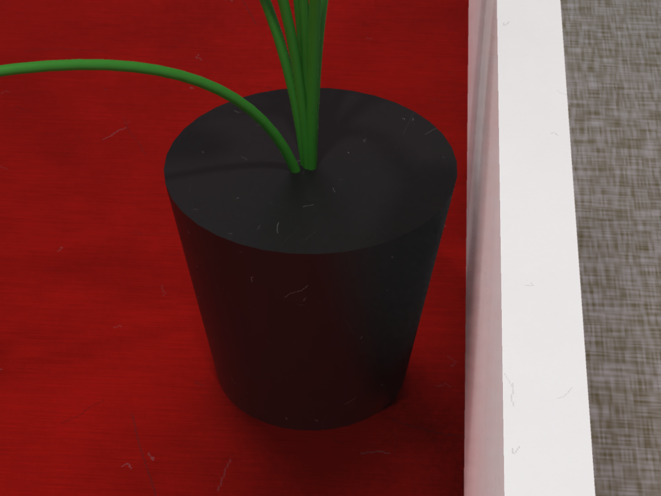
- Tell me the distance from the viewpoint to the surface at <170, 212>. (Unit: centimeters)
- Around 88.2 centimetres.
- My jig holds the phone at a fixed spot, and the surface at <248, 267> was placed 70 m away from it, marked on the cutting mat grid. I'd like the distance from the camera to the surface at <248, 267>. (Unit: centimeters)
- That 70 m doesn't fit this picture. I'd estimate 69.6 centimetres.
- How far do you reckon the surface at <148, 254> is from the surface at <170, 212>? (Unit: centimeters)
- About 3.4 centimetres apart.
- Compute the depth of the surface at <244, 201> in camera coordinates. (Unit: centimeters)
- That's 71 centimetres.
